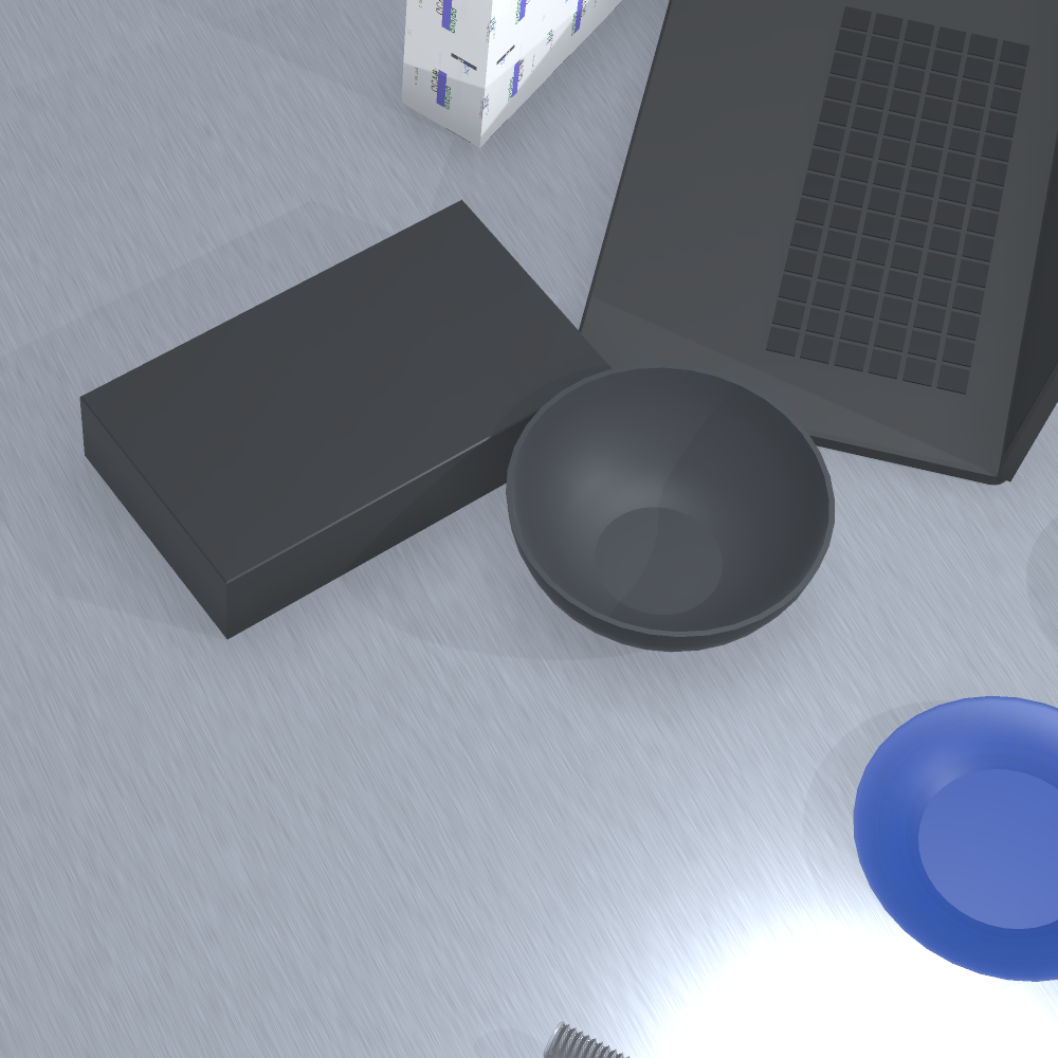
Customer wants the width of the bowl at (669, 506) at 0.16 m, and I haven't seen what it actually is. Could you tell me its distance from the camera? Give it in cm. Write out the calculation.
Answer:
Physical span ≈ 16.6 cm
Opposite edges: (508, 507), (834, 507)
Span in pixels = 834 - 508 = 326 px
Focal length ≈ 3150 px
Distance = focal length · physical span / span in pixels = 3150 · 16.6 / 326 = 160.4 cm
